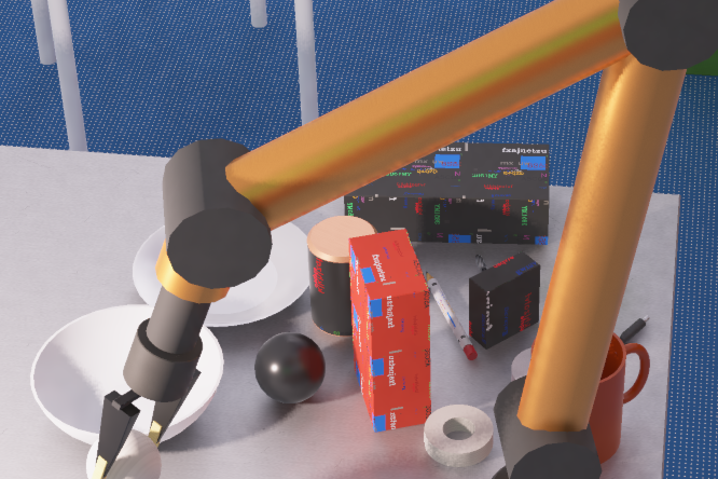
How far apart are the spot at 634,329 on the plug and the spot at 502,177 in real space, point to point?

about 0.24 meters

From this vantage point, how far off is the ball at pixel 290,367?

about 2.09 meters

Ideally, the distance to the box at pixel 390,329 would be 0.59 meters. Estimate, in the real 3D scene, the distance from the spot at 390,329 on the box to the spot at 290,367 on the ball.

about 0.13 meters

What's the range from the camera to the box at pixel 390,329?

about 2.02 meters

